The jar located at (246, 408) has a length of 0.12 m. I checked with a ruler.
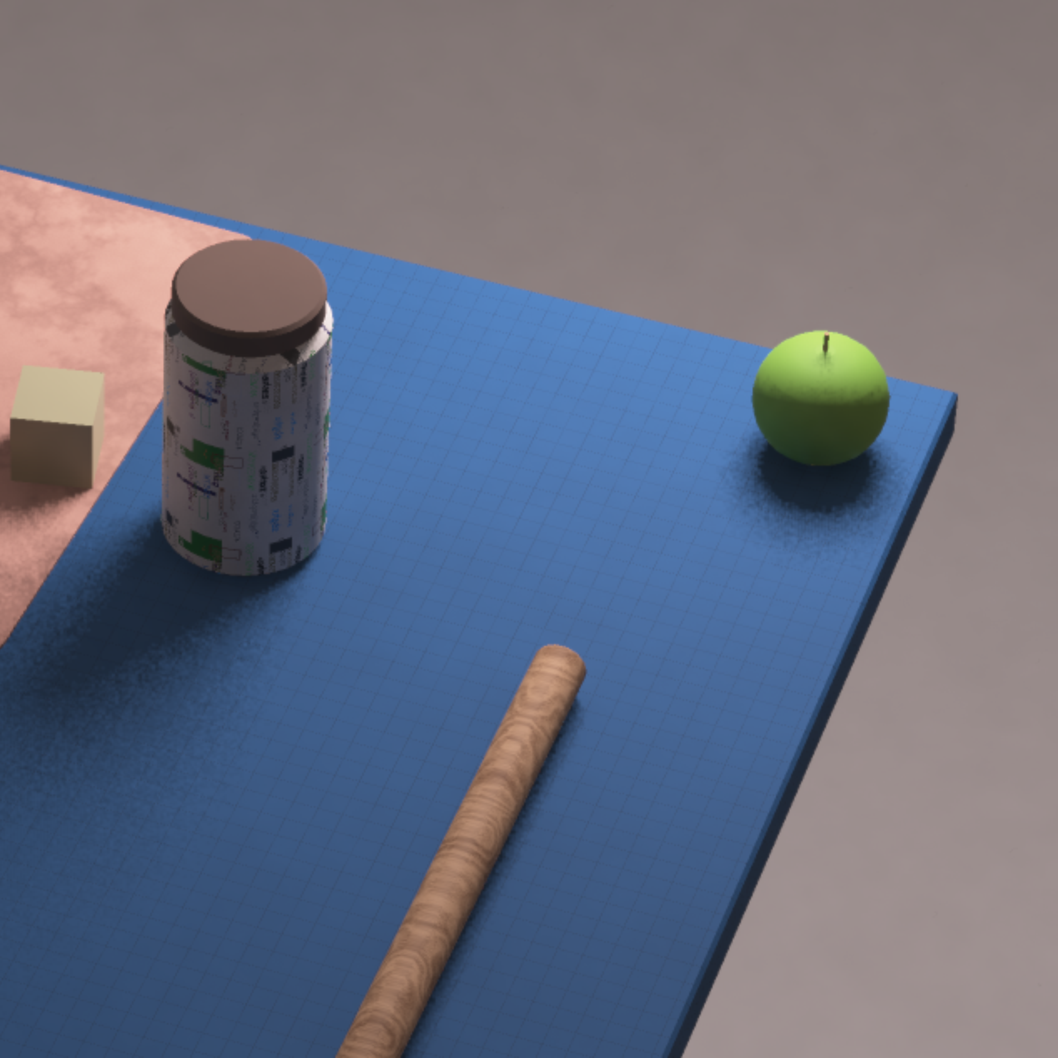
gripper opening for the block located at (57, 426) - 0.03 m
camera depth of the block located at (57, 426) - 2.44 m
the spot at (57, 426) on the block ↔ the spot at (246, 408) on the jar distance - 0.1 m
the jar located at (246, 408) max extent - 0.12 m
